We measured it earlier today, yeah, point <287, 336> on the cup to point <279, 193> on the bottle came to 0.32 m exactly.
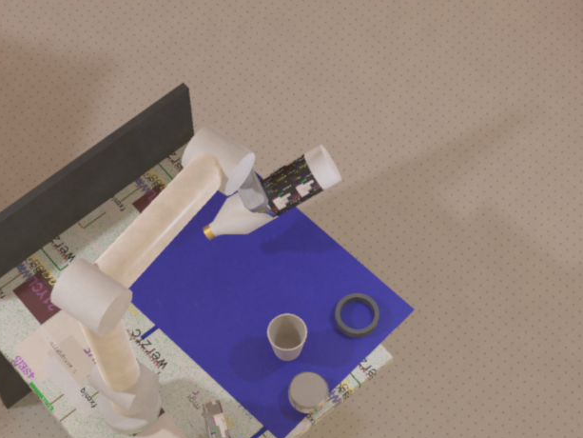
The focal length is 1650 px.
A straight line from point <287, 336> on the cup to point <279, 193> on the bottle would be 0.32 m long.
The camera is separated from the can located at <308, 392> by 3.44 m.
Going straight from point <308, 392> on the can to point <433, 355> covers 0.84 m.
